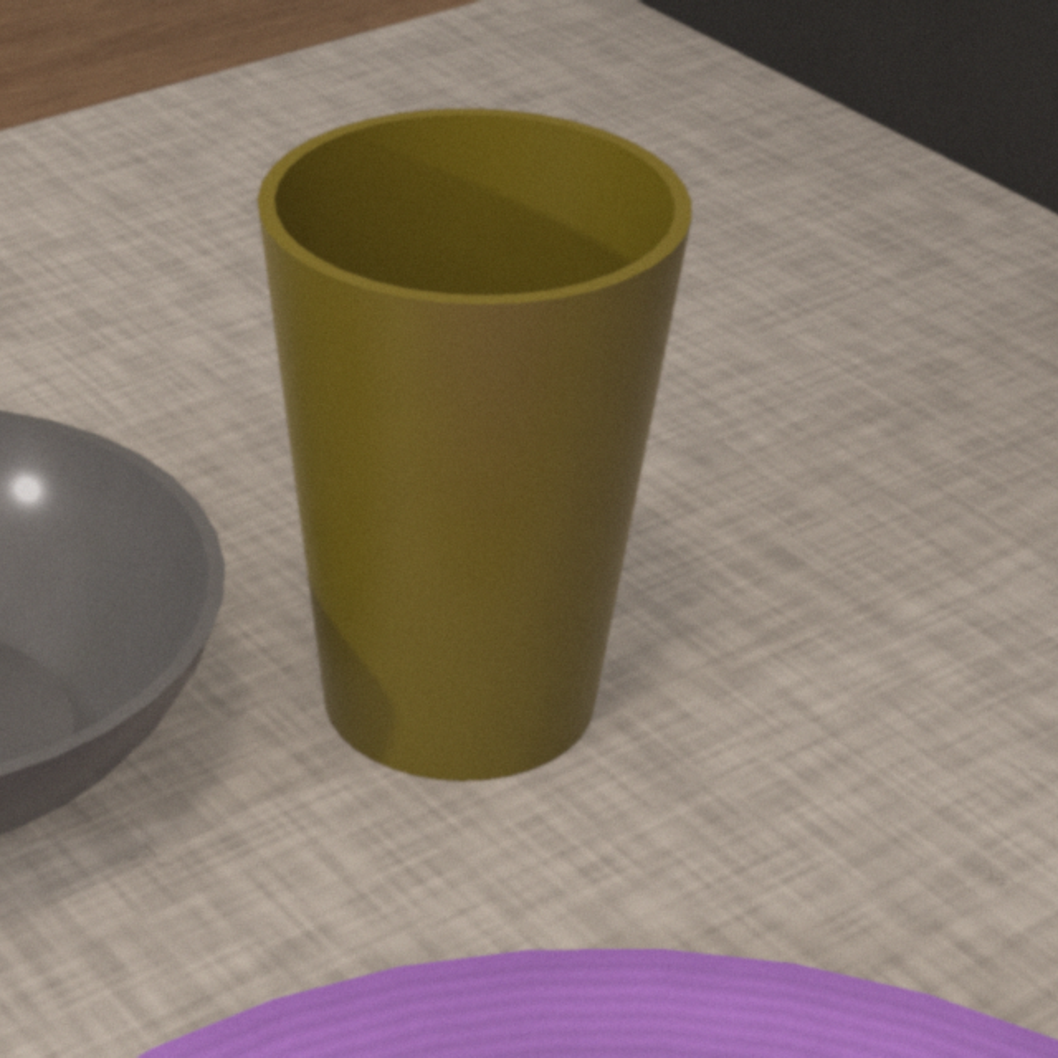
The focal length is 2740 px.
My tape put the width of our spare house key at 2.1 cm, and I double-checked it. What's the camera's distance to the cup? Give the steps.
Real span ≈ 6.4 cm
Edge pixels: (292, 466), (649, 418)
Span in the image = sqrt((649 - 292)^2 + (466 - 418)^2) = 360 px
Depth = focal length * real span / span in the image = 2740 * 6.4 / 360 = 48.7 cm
